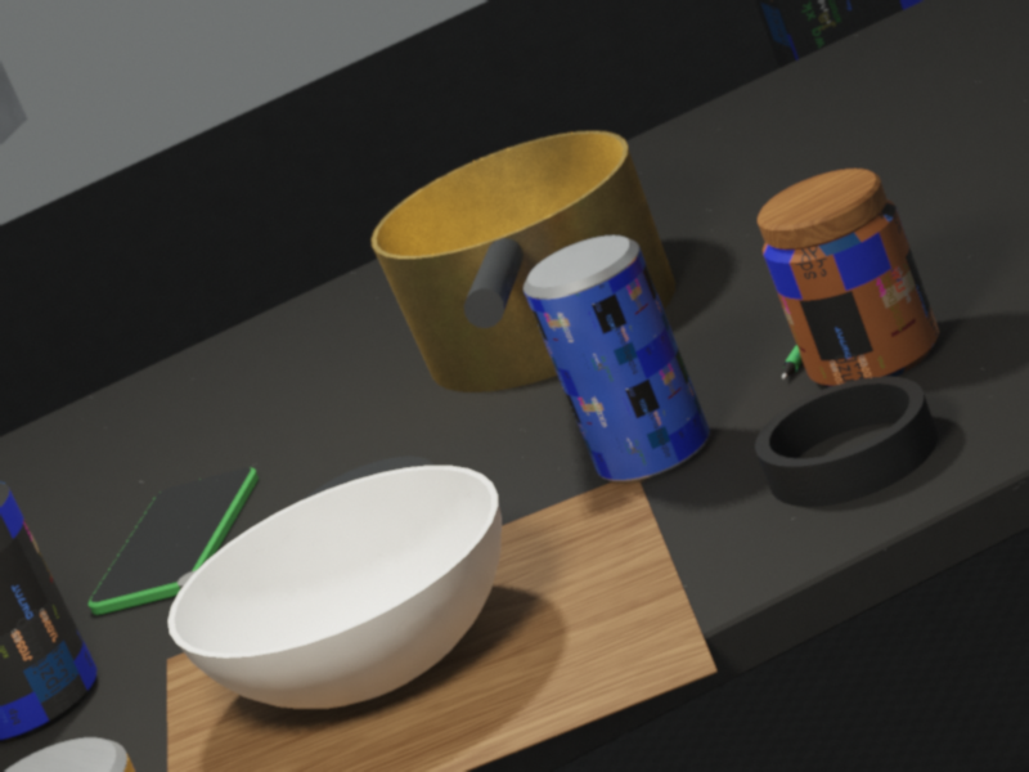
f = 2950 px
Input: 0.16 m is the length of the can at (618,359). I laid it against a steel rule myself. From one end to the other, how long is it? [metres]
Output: 0.16 metres
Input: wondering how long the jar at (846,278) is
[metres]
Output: 0.14 metres
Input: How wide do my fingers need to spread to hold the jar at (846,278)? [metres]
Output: 0.09 metres
